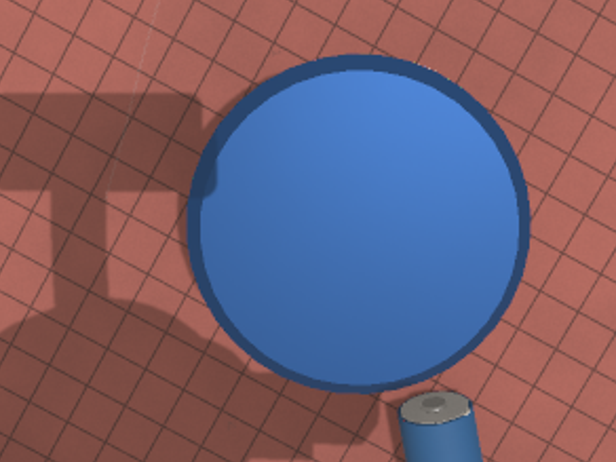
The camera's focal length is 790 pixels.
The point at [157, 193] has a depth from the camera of 8.8 inches.
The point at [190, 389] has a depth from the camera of 9.3 inches.
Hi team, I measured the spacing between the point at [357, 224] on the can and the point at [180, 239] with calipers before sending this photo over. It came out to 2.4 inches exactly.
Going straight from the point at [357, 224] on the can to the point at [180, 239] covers 2.4 inches.
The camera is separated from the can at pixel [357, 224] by 7.5 inches.
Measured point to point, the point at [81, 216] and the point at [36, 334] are 1.5 inches apart.
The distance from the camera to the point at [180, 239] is 9 inches.
